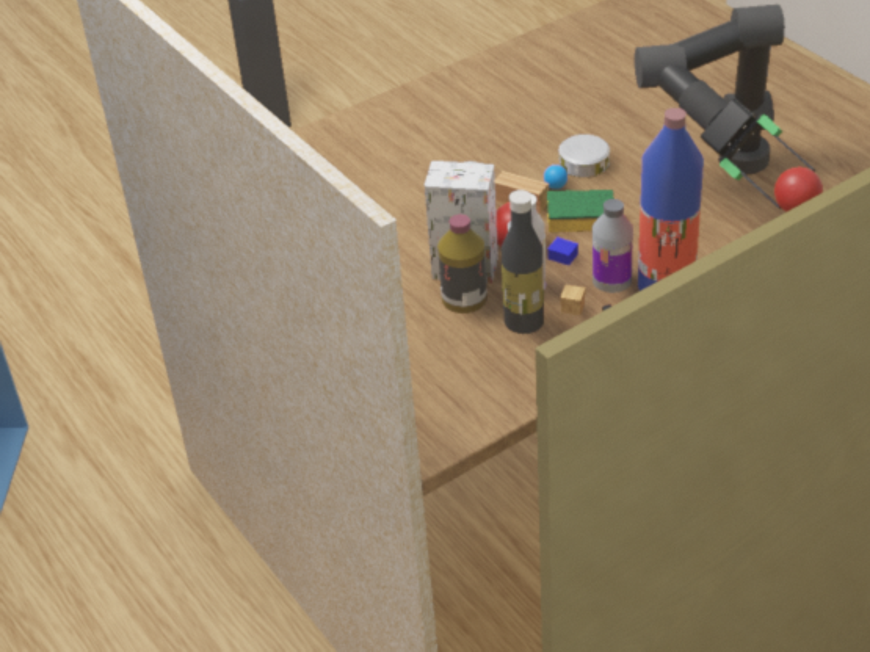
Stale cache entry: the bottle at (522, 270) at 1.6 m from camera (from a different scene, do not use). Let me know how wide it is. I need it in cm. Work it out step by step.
Distance from the camera ≈ 213.0 cm
Edges: (502, 261), (543, 261)
Apparent size = 543 − 502 = 41 px
Focal length ≈ 1490 px
True size = distance from the camera × apparent size ÷ focal length = 213.0 × 41 ÷ 1490 = 5.9 cm
